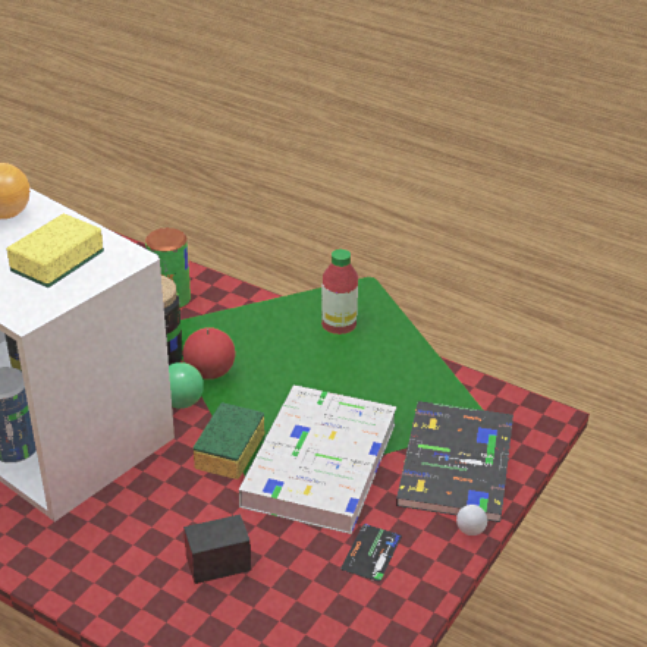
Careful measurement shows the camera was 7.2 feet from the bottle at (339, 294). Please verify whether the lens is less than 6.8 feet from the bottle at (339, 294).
nope
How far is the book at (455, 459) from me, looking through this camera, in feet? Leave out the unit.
6.4
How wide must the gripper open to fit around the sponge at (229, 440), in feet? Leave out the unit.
0.3
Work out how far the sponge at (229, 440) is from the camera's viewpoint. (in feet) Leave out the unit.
6.3
